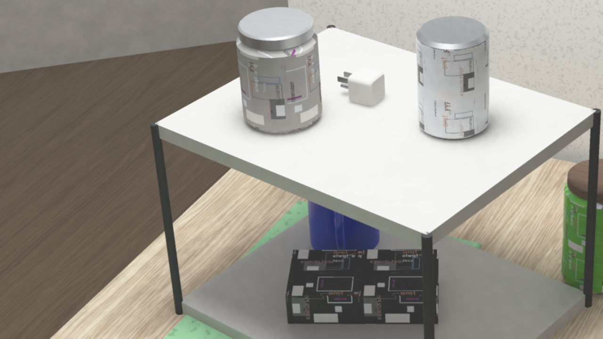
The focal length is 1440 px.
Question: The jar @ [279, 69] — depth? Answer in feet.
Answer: Depth: 4.8 ft.

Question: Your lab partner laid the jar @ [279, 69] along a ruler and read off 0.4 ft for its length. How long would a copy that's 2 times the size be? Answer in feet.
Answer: That comes to 0.8 ft.

